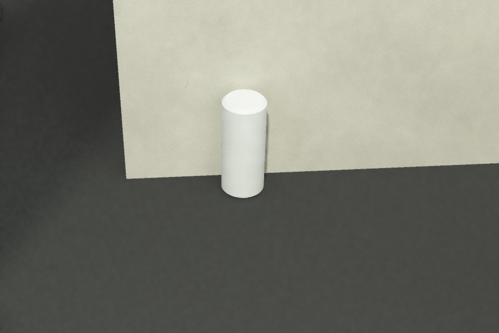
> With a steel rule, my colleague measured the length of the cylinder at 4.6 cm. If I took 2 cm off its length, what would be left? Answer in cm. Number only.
2.6
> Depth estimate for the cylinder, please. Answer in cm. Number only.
34.3
